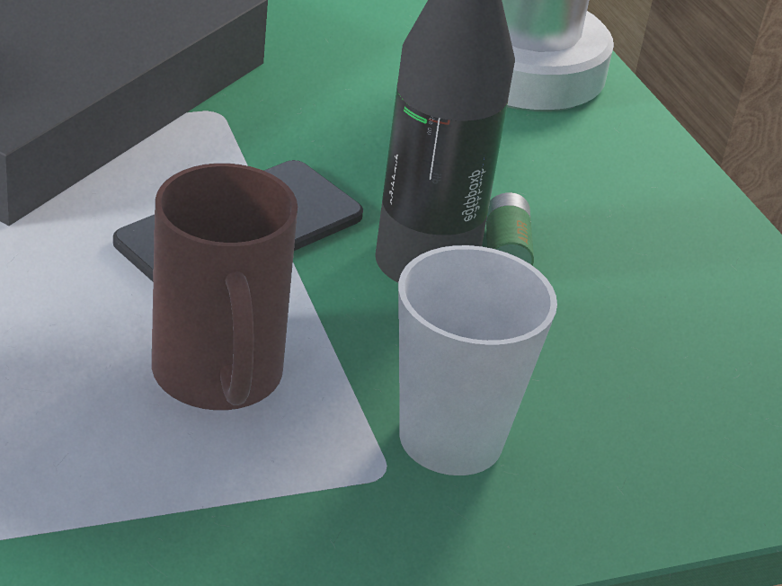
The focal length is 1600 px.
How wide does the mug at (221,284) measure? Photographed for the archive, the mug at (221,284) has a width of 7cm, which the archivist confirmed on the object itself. 7cm
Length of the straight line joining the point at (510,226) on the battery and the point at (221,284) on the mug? I get 23cm.
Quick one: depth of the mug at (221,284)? 79cm.
